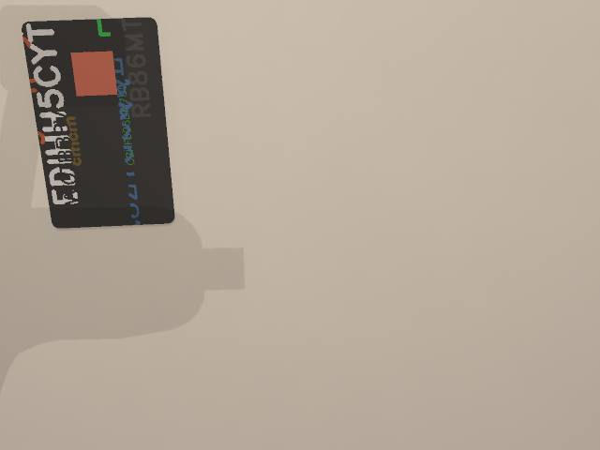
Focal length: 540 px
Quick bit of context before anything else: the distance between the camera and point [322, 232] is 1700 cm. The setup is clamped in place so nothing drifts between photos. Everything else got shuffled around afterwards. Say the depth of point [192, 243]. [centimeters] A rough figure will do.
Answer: It's 24 cm away.
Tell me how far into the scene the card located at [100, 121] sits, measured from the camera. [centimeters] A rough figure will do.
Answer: Looks like 23 cm.
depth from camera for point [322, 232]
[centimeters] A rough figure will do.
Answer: That 1700 cm doesn't fit this picture. I'd estimate 25 cm.
